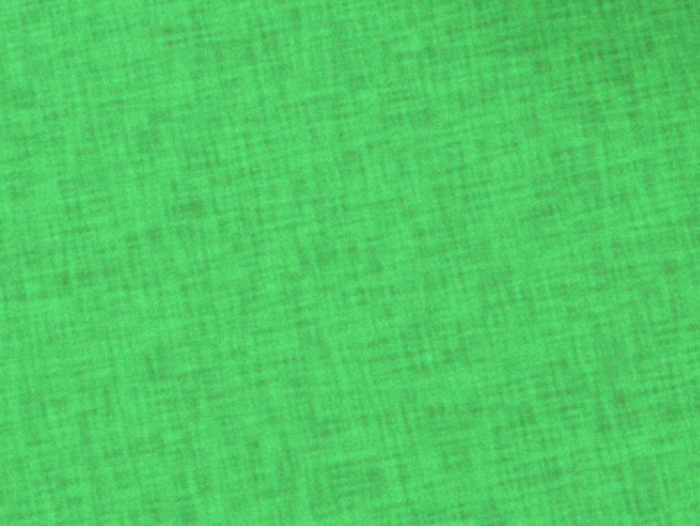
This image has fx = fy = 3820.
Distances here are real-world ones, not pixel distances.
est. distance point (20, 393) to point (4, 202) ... 2.3 inches
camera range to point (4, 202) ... 43.6 inches
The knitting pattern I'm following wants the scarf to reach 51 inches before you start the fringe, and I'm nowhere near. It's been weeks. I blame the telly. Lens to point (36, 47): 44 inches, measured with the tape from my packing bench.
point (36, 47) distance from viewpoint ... 44 inches
